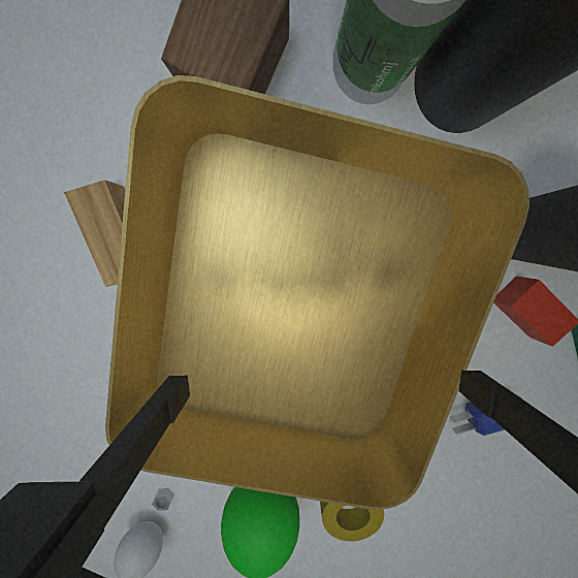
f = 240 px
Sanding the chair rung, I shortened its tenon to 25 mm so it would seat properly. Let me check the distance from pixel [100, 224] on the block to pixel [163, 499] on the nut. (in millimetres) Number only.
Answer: 256
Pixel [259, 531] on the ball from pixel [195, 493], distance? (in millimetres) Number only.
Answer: 99
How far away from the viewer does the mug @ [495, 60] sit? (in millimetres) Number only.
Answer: 120
